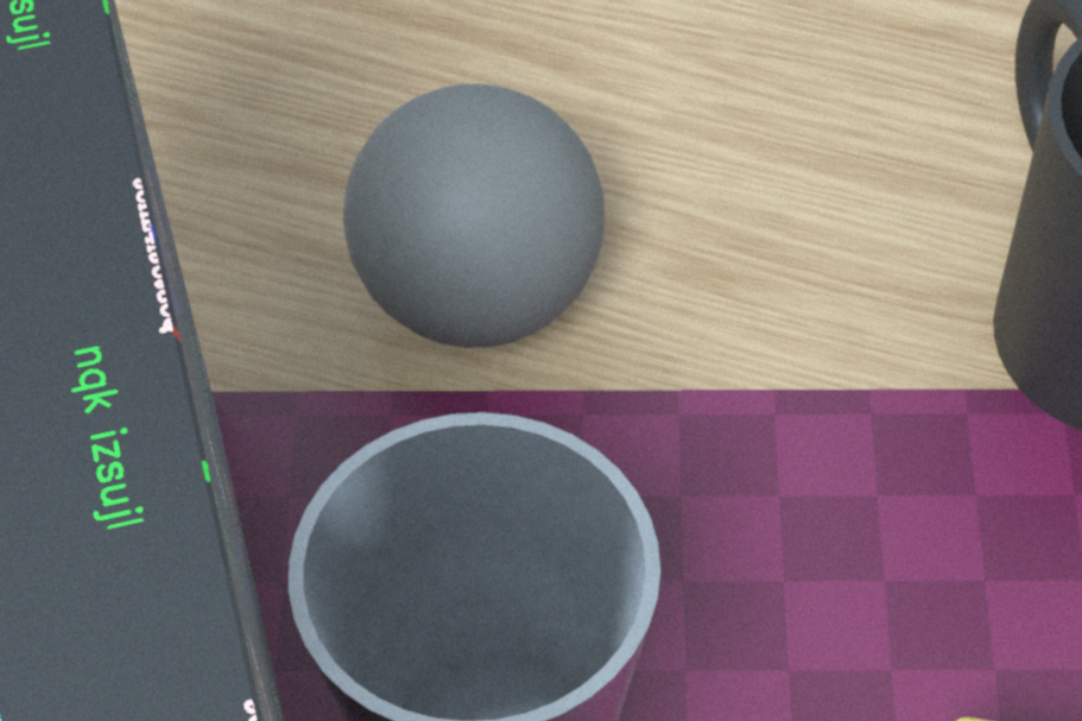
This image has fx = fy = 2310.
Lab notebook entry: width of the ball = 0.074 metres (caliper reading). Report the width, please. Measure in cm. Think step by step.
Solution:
Physical size = 7.4 cm, as given
There's nothing to calculate: the width is 7.4 cm.
